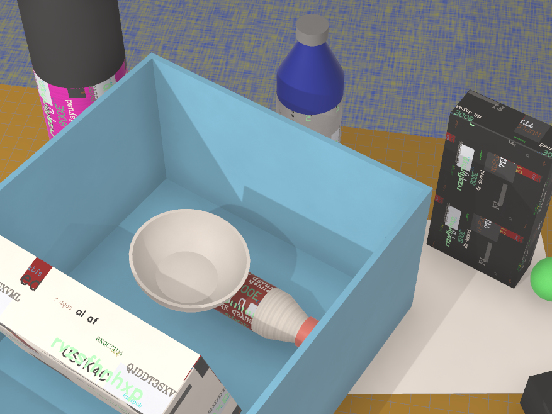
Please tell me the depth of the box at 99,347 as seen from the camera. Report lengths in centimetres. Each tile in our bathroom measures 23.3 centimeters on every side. 77.9
